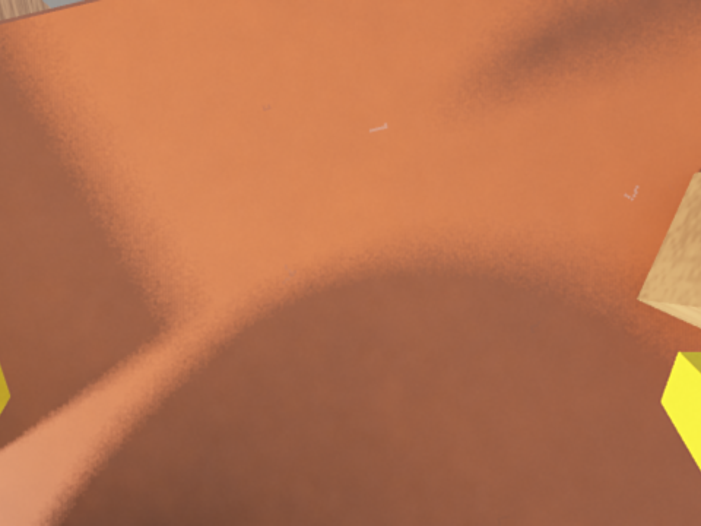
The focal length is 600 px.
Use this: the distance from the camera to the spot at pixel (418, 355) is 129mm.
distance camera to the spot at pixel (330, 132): 128mm
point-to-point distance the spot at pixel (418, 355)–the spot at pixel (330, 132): 51mm
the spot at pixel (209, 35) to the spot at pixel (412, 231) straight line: 60mm
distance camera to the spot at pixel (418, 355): 129mm
